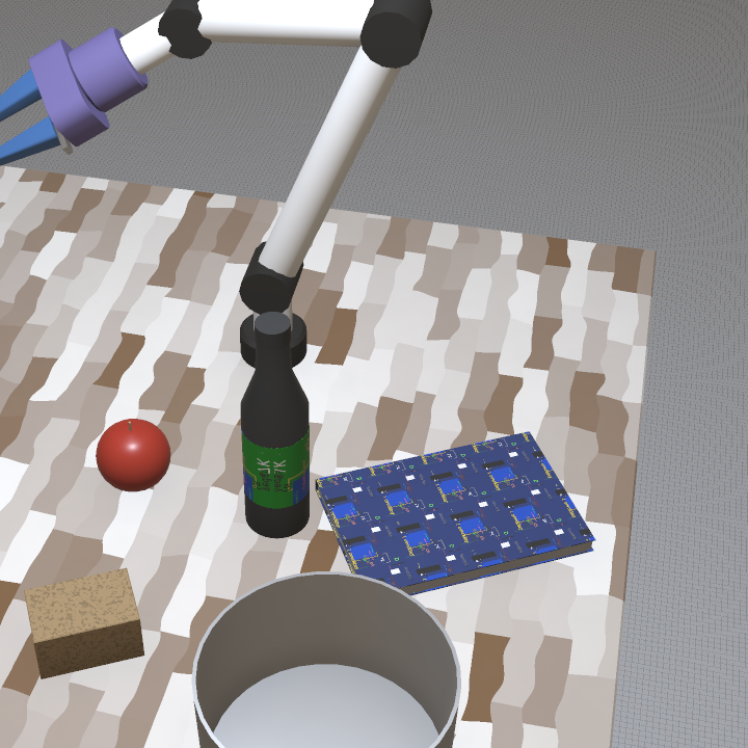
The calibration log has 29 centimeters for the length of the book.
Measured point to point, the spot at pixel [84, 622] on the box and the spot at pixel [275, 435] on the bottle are 29 centimeters apart.
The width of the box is 11 centimeters.
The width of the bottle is 8 centimeters.
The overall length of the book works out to 29 centimeters.
